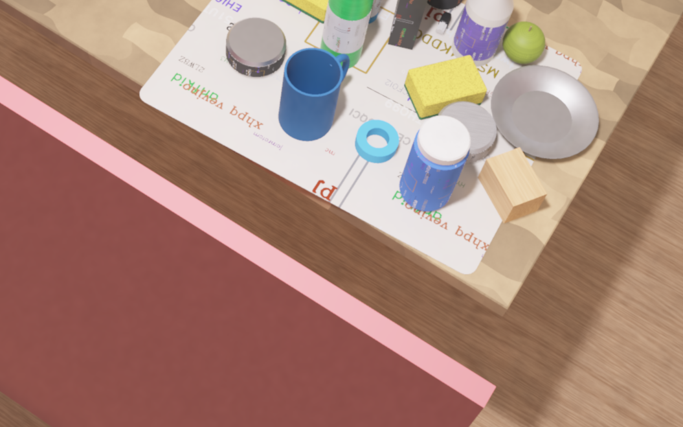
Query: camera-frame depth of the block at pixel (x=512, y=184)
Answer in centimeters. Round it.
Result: Approx. 146 cm
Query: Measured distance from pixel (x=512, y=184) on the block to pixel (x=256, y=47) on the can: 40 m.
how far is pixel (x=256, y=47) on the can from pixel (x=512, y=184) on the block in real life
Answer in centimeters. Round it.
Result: About 40 cm, going by the photo. Is 40 m a typo?
